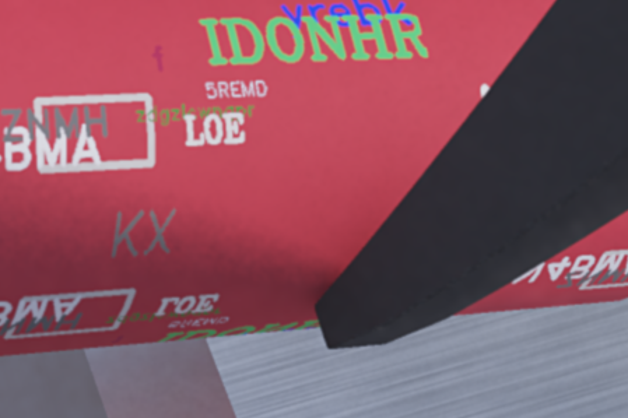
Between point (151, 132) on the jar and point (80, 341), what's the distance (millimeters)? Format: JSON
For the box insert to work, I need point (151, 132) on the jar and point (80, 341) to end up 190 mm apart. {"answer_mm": 35}
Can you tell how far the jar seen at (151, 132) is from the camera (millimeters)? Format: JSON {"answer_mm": 334}
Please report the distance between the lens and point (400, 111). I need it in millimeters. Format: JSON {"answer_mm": 352}
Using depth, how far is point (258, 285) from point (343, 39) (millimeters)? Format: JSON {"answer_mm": 36}
